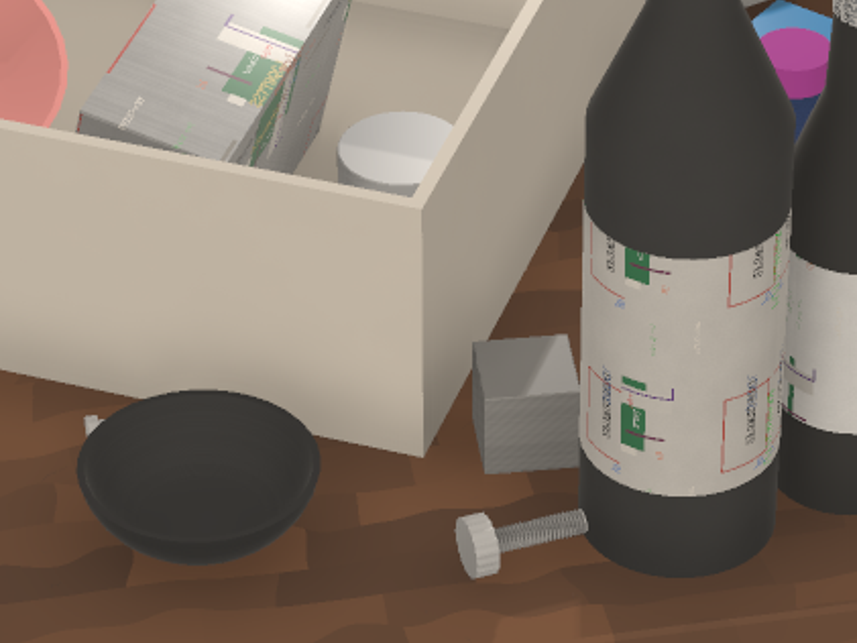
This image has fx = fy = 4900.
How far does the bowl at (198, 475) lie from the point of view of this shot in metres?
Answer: 1.9 m
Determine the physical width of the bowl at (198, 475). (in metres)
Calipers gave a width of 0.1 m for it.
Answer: 0.1 m
